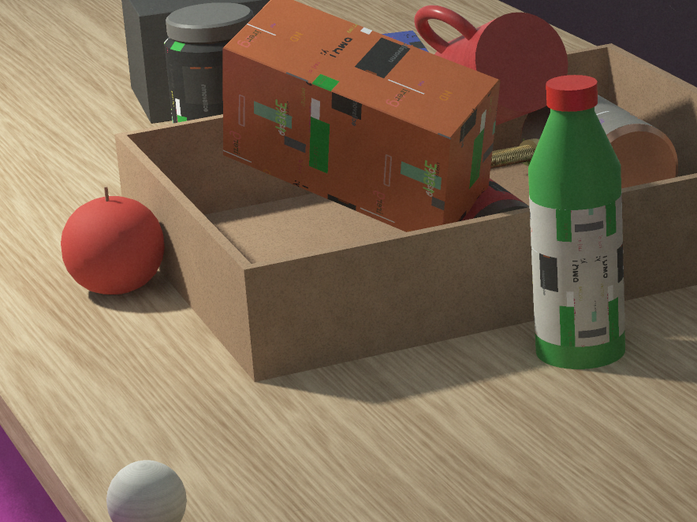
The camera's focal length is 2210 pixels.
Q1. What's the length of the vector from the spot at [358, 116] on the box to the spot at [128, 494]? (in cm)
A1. 34.7 cm

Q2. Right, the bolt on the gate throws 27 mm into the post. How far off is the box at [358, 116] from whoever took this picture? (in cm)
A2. 140.2 cm

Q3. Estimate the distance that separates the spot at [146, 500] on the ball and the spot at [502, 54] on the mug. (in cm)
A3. 53.5 cm

